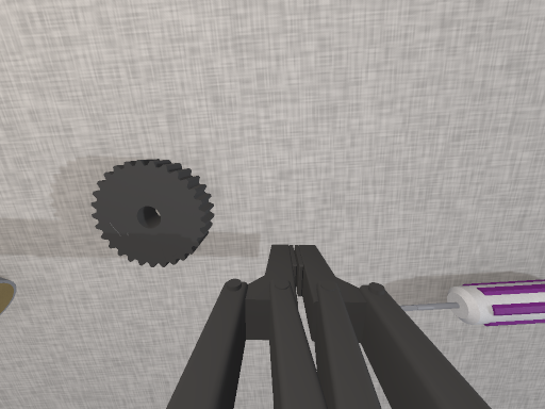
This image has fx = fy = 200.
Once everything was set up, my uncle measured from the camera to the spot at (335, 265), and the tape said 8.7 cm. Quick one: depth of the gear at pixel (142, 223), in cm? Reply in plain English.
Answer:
Depth: 7 cm.
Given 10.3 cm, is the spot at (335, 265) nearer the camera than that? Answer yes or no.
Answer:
Yes
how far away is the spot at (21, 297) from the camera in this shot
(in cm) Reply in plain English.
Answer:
Depth: 9 cm.
